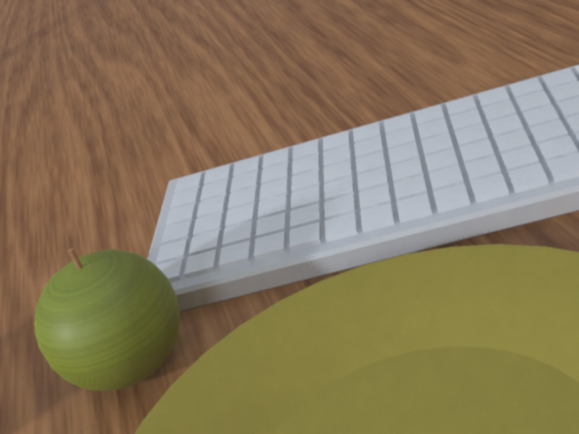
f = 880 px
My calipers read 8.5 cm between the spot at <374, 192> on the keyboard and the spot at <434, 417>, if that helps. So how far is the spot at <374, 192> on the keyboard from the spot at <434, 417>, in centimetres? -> 8.5
